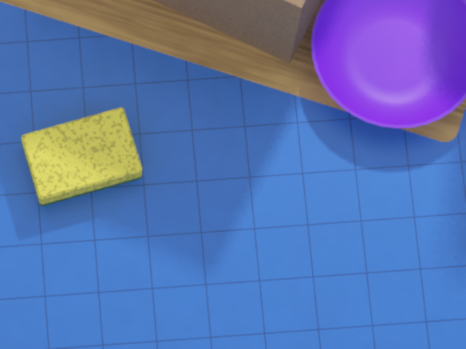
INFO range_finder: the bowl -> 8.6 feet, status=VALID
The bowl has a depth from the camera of 8.6 feet.
